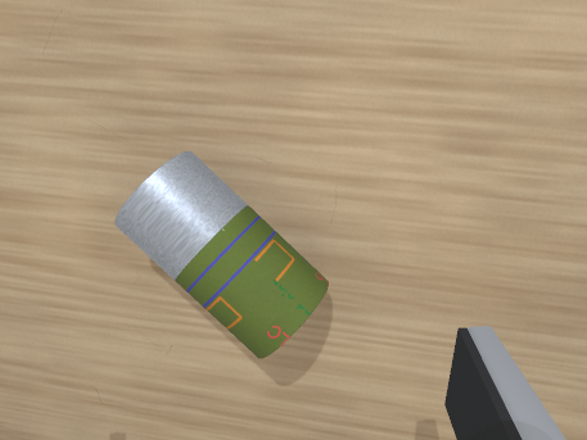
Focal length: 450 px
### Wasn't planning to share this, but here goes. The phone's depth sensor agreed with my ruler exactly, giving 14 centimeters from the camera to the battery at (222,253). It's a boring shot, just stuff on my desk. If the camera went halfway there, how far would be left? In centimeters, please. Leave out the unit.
7

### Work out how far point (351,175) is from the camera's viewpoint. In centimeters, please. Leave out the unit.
16.3

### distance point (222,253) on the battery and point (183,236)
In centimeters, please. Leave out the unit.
1.3

